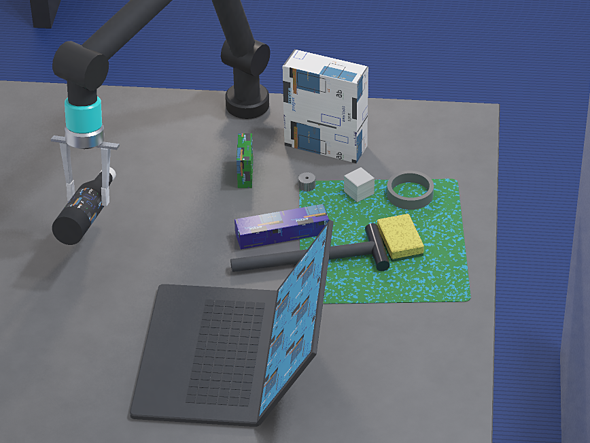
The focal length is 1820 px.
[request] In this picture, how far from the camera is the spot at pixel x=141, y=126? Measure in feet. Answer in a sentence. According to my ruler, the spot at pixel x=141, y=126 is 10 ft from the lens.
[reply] The spot at pixel x=141, y=126 sits 10 ft from the camera.
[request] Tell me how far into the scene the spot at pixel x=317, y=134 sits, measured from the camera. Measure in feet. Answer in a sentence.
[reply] Relative to the camera, the spot at pixel x=317, y=134 sits at a depth of 10 ft.
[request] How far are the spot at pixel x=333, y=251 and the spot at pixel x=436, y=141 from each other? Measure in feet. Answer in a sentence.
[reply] Between the spot at pixel x=333, y=251 and the spot at pixel x=436, y=141, the distance is 1 ft.
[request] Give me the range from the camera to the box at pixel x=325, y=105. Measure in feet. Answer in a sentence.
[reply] Measured from the camera, the box at pixel x=325, y=105 is 10 ft away.
